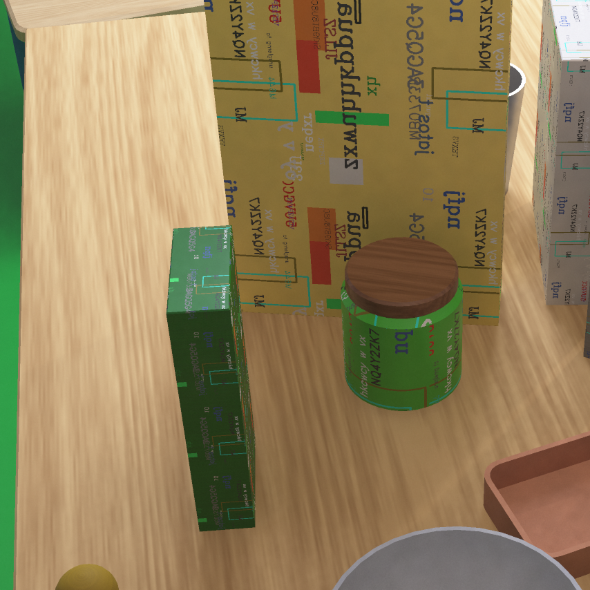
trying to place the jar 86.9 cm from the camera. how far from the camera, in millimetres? Maybe 974 mm.
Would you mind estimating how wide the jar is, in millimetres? I'd put it at 87 mm.
